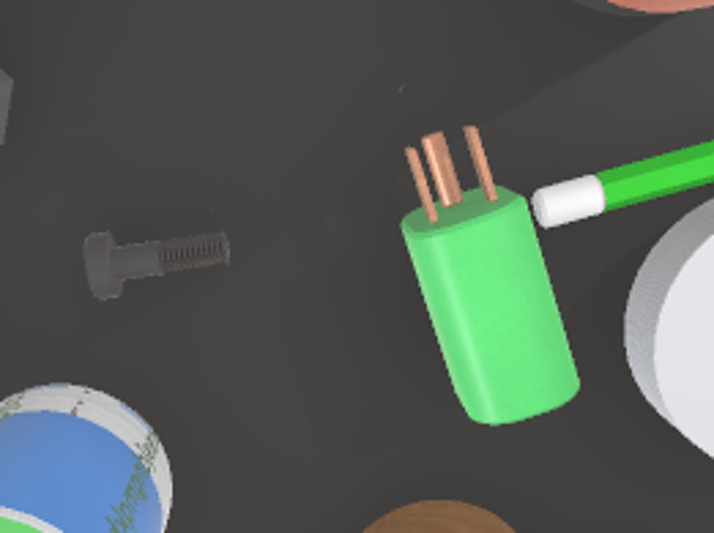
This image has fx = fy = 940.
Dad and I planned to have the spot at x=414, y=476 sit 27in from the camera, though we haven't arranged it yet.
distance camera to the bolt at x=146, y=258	8in
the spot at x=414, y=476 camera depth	9in
